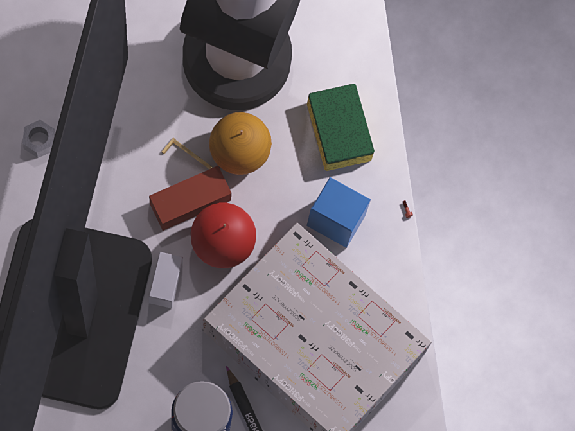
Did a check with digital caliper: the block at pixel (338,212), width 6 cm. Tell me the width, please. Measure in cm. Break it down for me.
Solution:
Physical span: about 6.0 cm (given)
There's nothing to calculate: the width is 6.0 cm.
